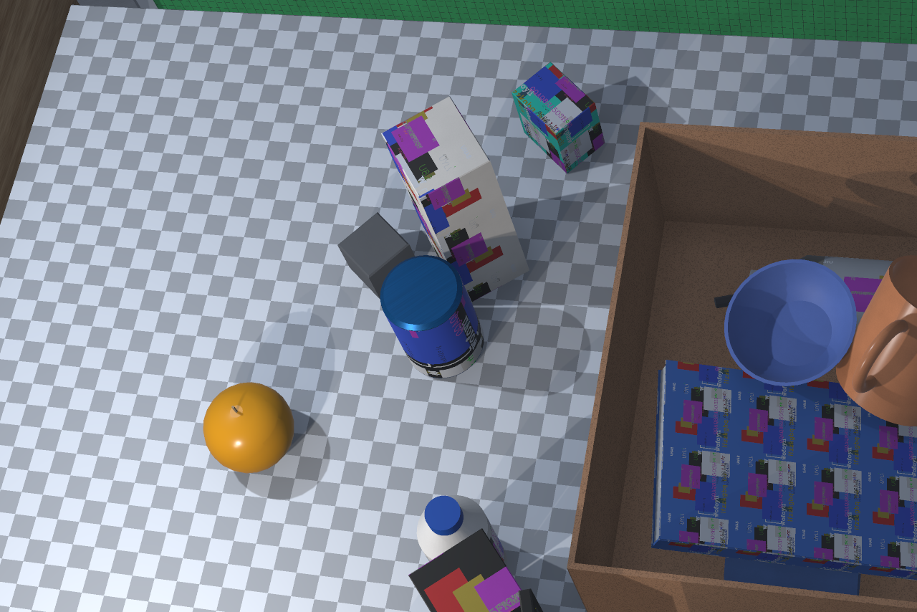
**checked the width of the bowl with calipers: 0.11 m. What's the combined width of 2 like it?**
That would be 0.22 m.

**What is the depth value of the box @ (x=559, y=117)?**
The box @ (x=559, y=117) has a depth from the camera of 1.79 m.

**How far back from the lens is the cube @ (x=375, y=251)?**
The depth of the cube @ (x=375, y=251) is 1.79 m.

